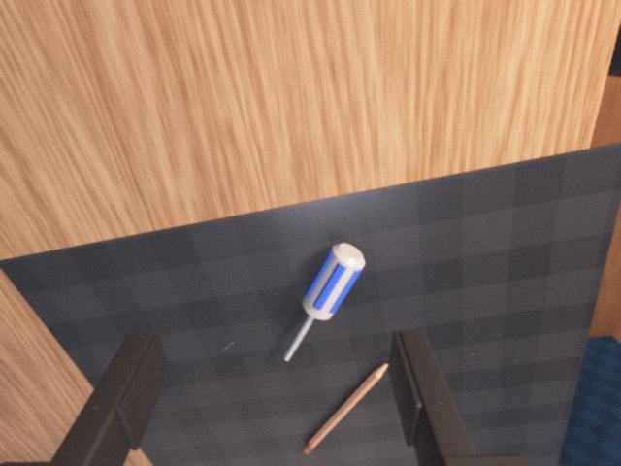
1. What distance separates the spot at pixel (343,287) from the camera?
approximately 8 inches
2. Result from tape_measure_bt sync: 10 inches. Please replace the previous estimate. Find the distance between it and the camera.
10 inches
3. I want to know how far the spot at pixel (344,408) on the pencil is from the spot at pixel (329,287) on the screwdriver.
approximately 7 inches
